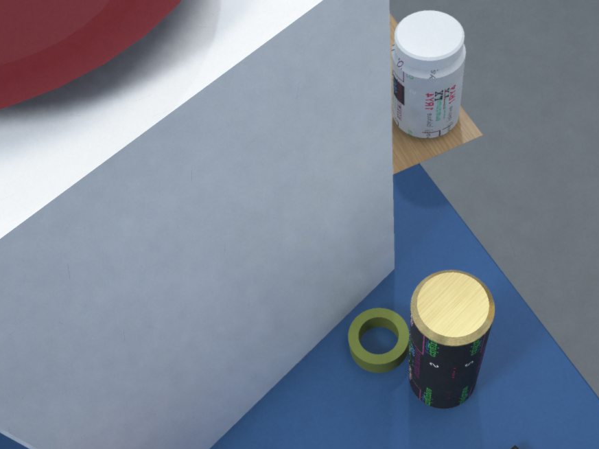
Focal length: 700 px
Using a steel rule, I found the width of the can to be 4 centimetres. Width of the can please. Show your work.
Real size ≈ 4.0 cm (your figure)
There's nothing to calculate: the width is 4.0 cm.
